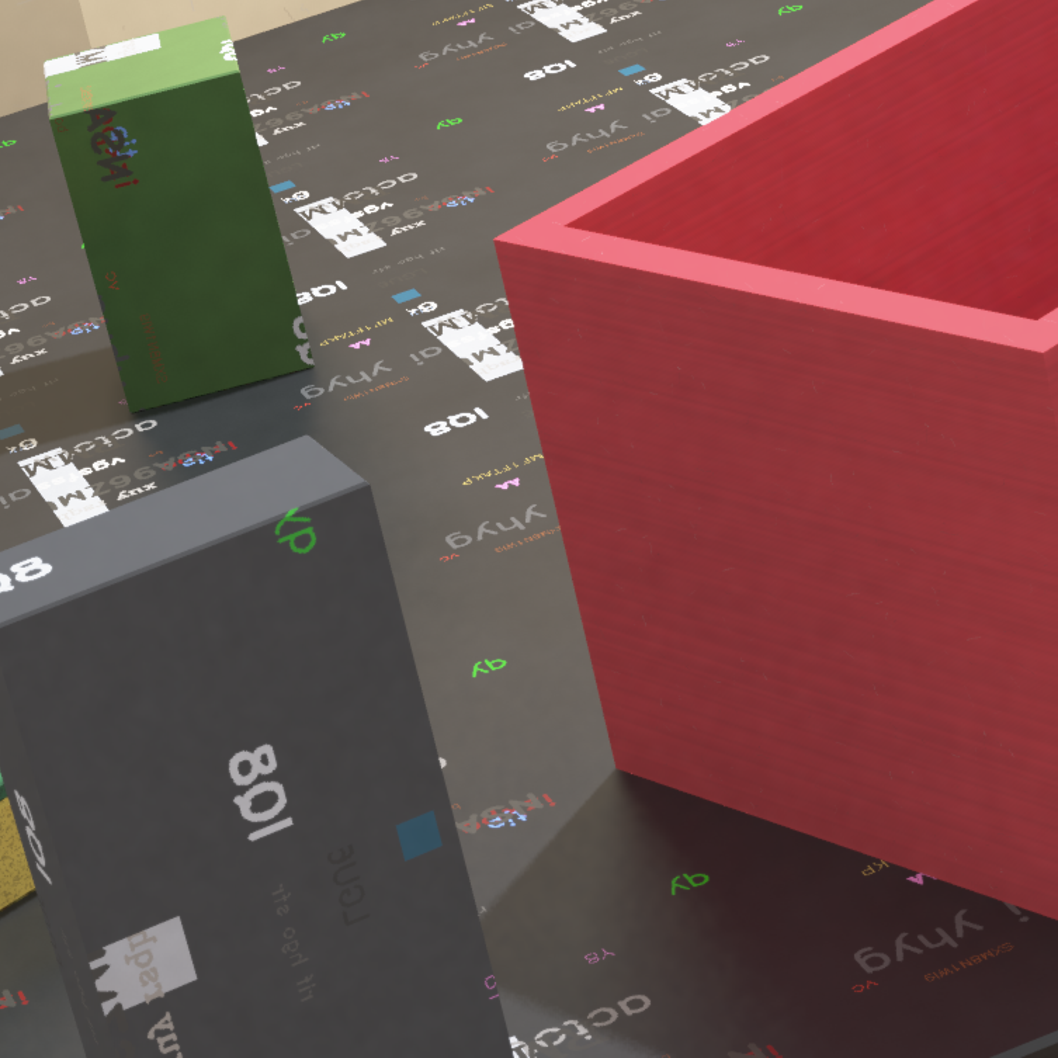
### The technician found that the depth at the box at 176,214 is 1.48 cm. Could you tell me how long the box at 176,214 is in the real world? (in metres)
0.14 metres

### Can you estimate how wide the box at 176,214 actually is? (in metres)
0.07 metres

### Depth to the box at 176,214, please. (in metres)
It looks closer to 1.48 metres, so I'd double-check that 1.48 cm.

